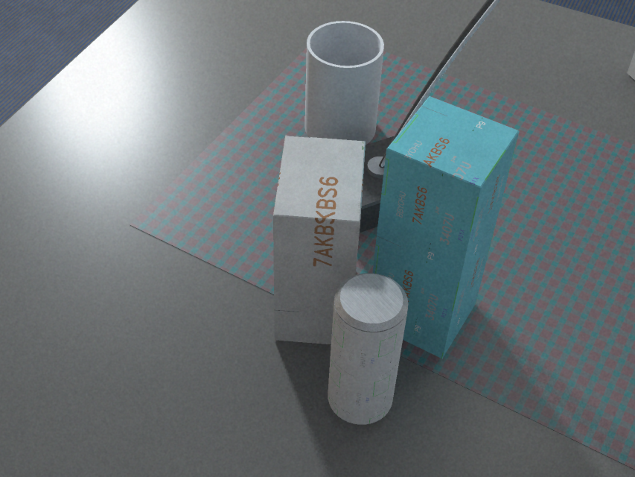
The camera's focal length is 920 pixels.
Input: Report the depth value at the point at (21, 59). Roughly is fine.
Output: Approx. 235 centimeters
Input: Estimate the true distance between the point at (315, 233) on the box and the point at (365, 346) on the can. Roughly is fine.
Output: Approx. 9 centimeters
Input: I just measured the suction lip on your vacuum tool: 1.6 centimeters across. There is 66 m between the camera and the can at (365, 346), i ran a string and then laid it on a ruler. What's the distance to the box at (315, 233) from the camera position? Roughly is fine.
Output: Approx. 69 centimeters
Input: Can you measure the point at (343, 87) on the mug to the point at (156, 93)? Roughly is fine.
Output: Approx. 23 centimeters
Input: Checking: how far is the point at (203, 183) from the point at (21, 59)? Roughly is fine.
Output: Approx. 162 centimeters
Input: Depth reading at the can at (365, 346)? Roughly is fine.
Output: That 66 m doesn't fit this picture. I'd estimate 66 centimeters.
